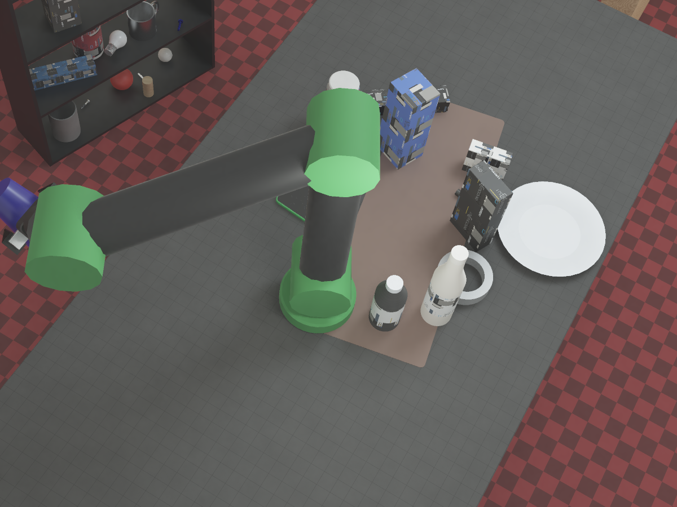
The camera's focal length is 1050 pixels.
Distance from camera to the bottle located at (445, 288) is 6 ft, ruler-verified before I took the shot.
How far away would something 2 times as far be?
12 ft
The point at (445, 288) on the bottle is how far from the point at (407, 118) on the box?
About 1.2 ft
